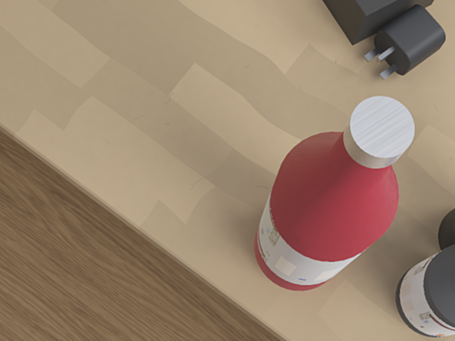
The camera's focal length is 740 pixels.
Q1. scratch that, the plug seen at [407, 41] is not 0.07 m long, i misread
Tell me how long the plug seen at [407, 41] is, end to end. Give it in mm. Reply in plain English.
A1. 65mm.

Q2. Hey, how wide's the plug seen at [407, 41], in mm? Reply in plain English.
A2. roughly 45mm

